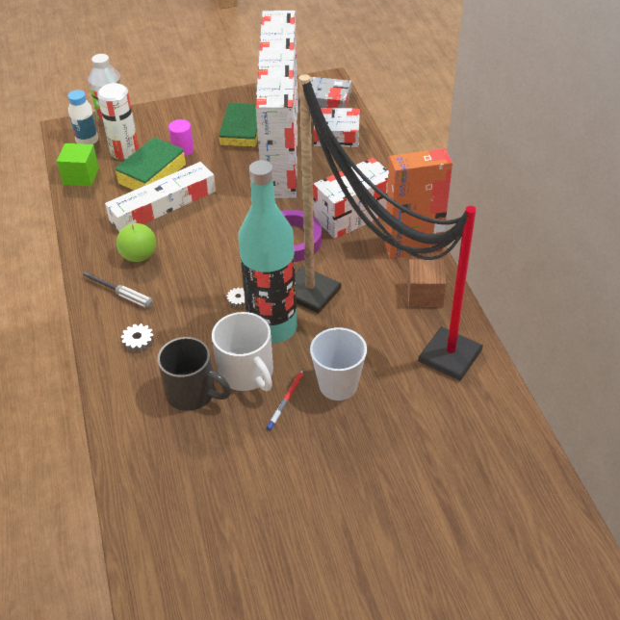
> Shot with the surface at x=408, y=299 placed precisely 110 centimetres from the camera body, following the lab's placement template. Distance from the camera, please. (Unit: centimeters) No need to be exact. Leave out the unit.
110
